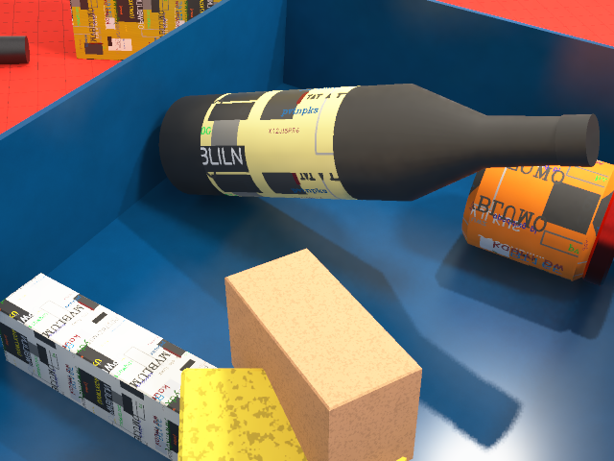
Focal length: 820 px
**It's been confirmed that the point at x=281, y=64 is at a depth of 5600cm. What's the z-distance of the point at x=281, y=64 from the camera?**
About 77.8cm, going by the photo. Is 5600cm a typo?

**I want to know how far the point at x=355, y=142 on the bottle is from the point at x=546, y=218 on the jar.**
14.1cm.

